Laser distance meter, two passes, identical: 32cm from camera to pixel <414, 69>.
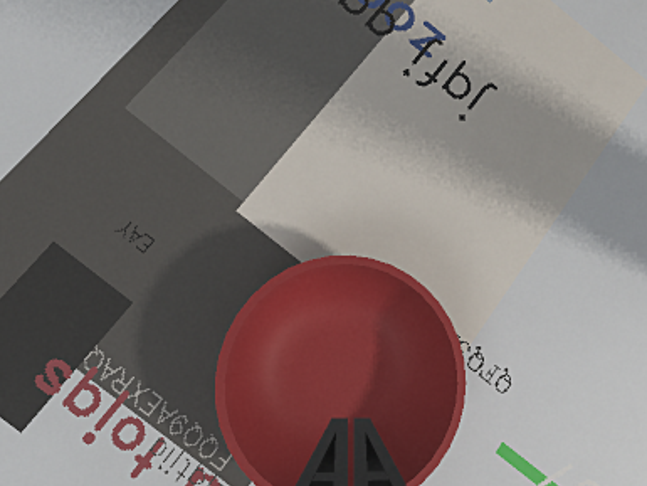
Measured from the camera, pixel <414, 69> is 32cm away.
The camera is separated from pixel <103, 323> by 28.9cm.
